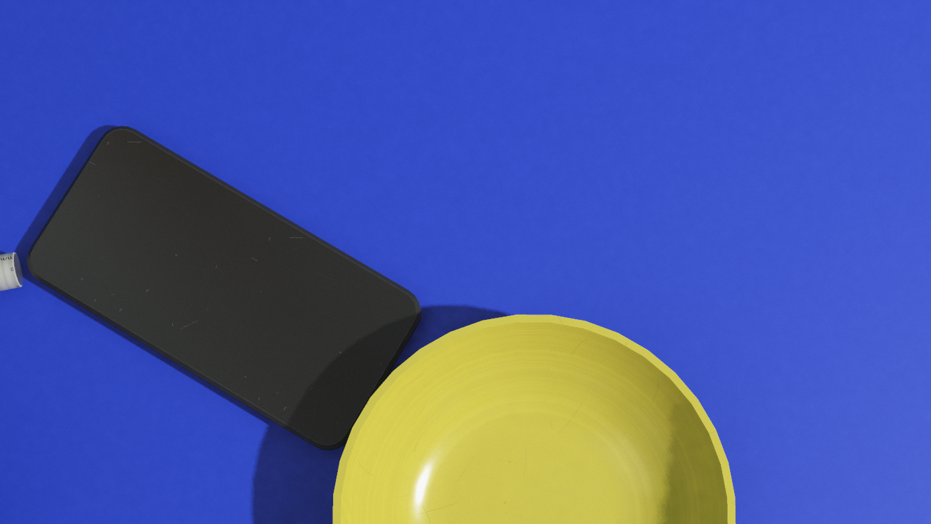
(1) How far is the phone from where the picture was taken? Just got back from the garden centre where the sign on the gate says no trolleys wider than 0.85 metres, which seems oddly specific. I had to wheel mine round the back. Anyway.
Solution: 0.767 metres.
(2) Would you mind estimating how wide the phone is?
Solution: 0.072 metres.
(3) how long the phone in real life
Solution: 0.149 metres.
